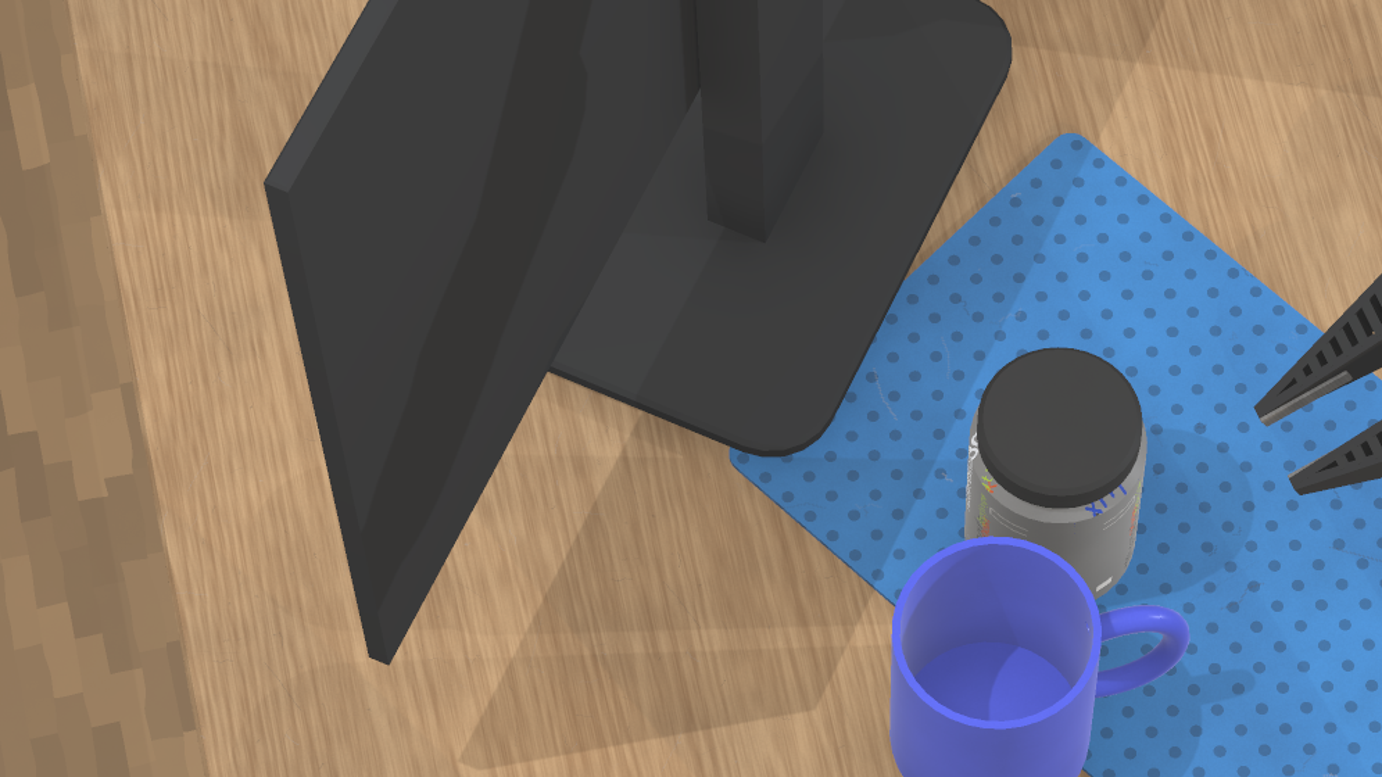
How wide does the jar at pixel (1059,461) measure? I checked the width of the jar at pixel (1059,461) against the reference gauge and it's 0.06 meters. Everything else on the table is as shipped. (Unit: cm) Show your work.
Real size = 6.0 cm (as stated)
No estimate is needed, so the answer is 6.0 cm.
